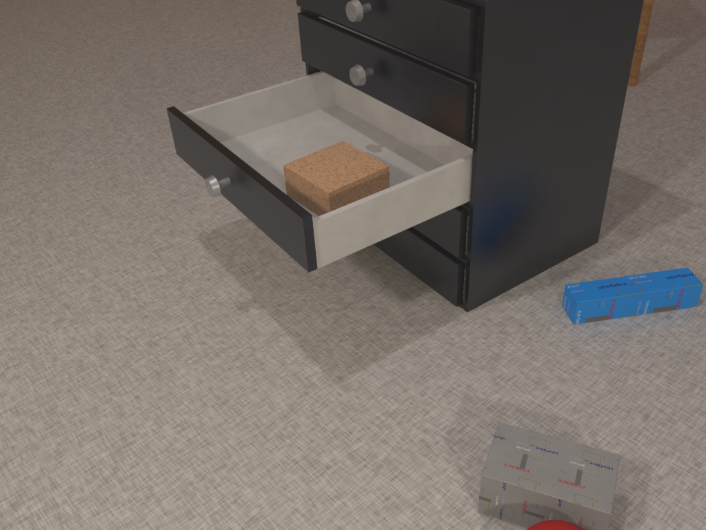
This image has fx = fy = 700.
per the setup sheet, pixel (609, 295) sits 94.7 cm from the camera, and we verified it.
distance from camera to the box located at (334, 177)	86.9 cm
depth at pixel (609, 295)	94.7 cm
